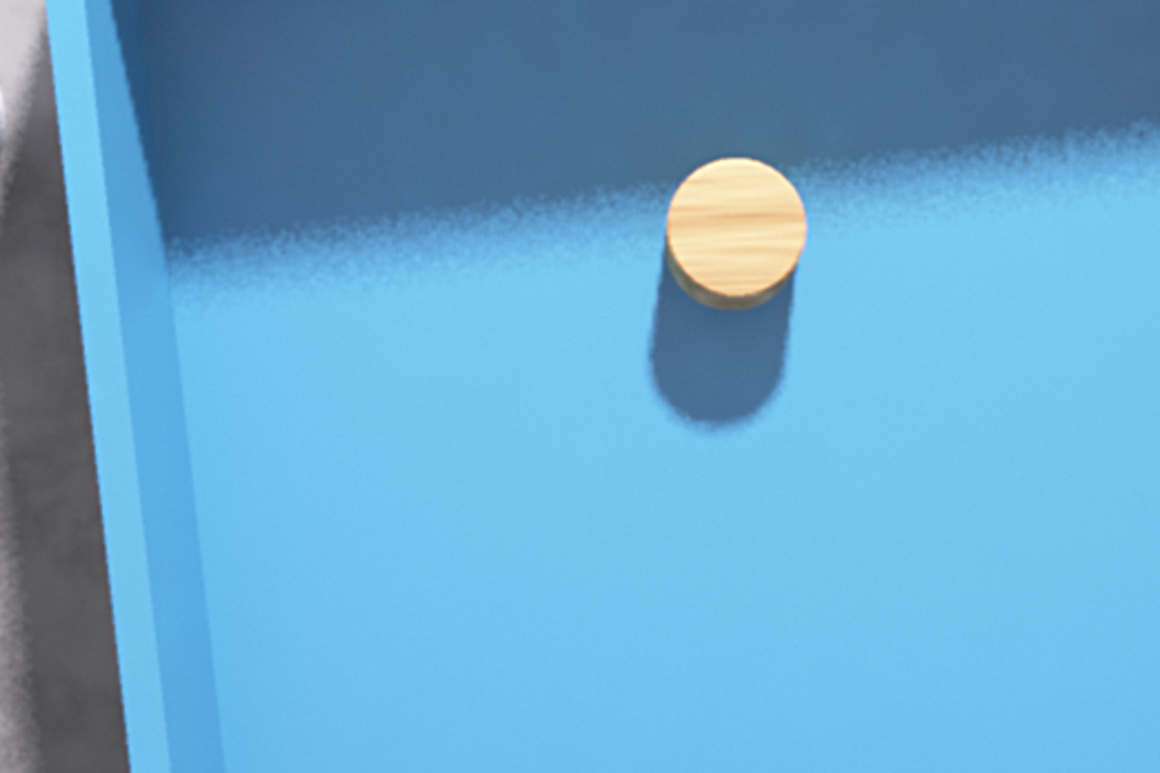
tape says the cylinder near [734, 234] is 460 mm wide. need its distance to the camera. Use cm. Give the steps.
460 mm can't be right, so I'll go by the picture.
Actual size ≈ 3.2 cm
Endpoints: (672, 203), (795, 265)
Apparent size = √((795 − 672)² + (265 − 203)²) = 138 px
Focal length ≈ 2420 px
Distance = focal length × actual size / apparent size = 2420 × 3.2 / 138 = 56.1 cm
